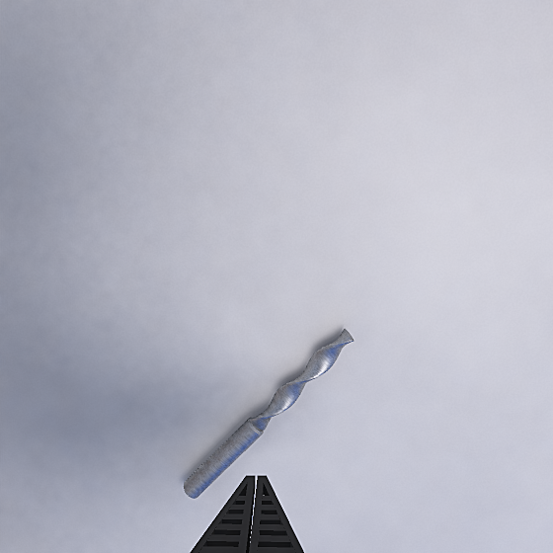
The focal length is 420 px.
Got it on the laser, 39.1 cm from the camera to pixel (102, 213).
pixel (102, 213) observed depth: 39.1 cm
